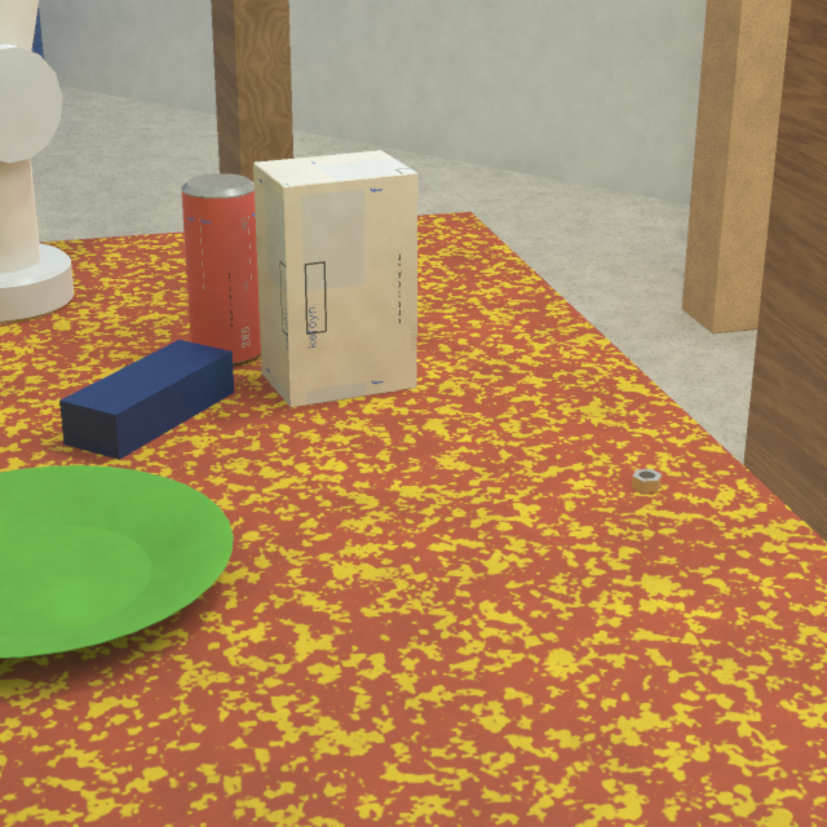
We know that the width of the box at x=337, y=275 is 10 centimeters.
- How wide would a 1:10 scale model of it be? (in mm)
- It works out to 10 millimeters.
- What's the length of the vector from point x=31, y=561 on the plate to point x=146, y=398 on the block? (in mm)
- It comes to 156 millimeters.
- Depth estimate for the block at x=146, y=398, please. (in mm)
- The depth is 878 millimeters.
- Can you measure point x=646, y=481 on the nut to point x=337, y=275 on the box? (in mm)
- 232 millimeters
